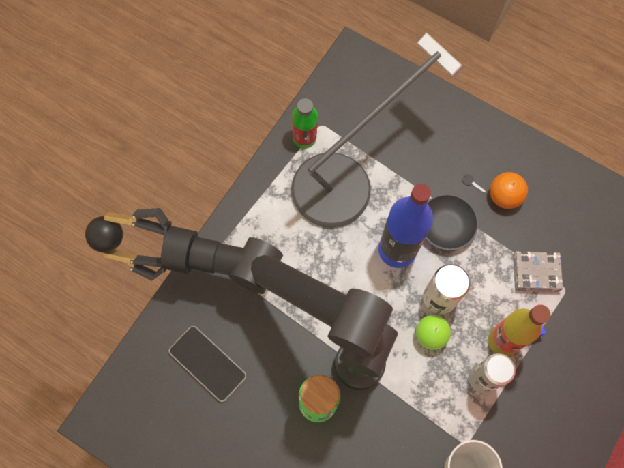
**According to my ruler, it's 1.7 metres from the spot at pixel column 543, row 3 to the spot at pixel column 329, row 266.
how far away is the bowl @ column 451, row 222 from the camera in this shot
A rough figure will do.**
1.5 metres.

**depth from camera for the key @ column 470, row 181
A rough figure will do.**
1.5 metres.

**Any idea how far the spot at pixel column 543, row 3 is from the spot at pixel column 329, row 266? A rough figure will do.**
1.7 metres.

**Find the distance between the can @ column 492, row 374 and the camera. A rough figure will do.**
1.3 metres.

